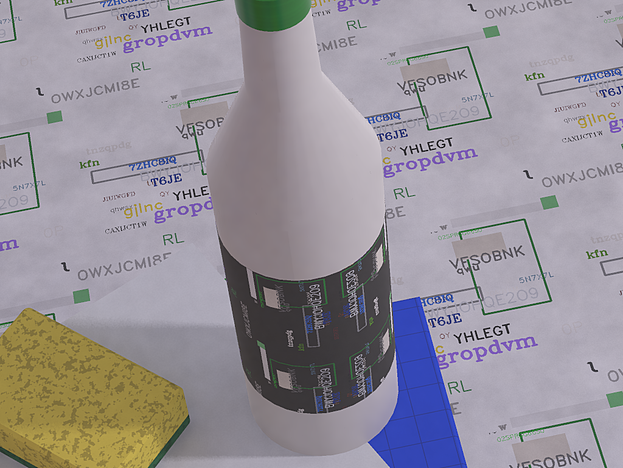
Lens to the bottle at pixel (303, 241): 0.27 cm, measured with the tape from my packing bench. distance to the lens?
Roughly 83.4 cm. The 0.27 cm figure must have the wrong number or unit.
